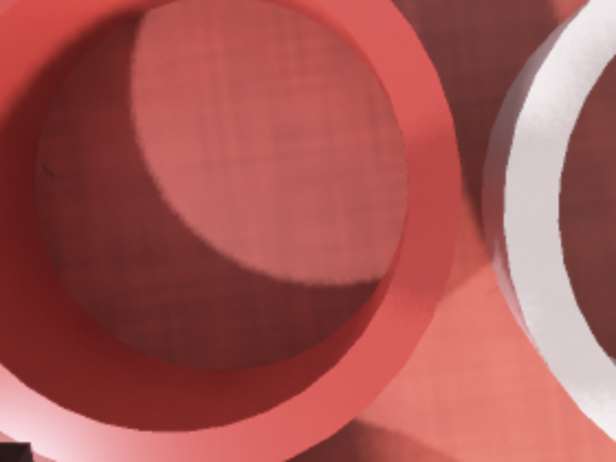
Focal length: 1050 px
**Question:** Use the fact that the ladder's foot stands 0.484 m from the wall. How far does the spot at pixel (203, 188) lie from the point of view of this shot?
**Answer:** Approx. 0.215 m.

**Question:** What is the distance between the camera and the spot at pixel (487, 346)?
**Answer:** Approx. 0.212 m.

